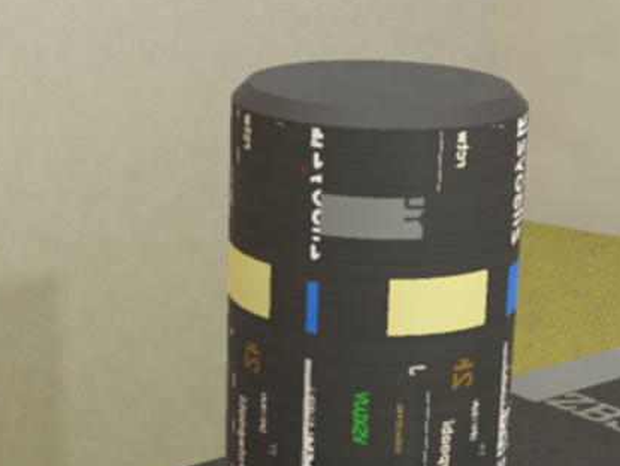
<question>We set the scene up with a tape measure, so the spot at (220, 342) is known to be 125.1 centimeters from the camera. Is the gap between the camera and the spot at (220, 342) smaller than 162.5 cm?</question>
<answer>Yes.</answer>
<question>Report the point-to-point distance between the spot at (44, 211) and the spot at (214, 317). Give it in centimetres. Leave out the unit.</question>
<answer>16.3</answer>
